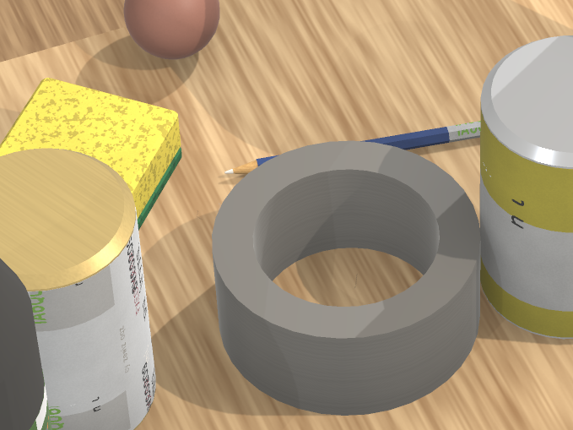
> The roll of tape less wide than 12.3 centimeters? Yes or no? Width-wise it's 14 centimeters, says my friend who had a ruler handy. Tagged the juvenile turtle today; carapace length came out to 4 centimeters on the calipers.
No.
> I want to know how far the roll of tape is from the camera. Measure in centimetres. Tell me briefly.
The depth is 168.4 centimeters.
